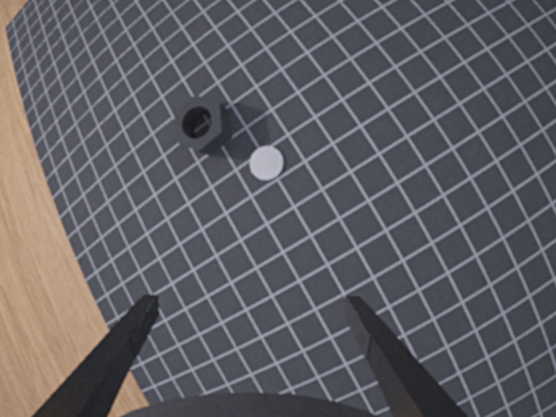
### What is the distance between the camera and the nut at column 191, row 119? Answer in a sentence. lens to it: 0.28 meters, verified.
Measured from the camera, the nut at column 191, row 119 is 0.28 meters away.

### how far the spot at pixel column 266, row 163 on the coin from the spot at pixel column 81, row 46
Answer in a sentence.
Taking depth into account, the spot at pixel column 266, row 163 on the coin and the spot at pixel column 81, row 46 are 0.253 meters apart.

